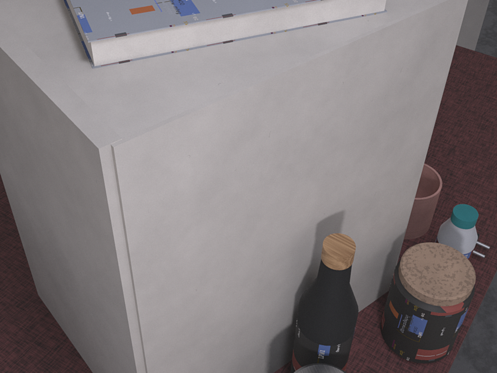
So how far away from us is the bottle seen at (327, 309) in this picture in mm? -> 636 mm
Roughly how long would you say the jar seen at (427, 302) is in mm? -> 142 mm
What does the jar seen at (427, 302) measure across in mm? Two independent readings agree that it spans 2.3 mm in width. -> 2.3 mm can't be right. It looks like about 85 mm.
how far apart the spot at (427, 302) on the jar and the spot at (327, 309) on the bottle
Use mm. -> 135 mm
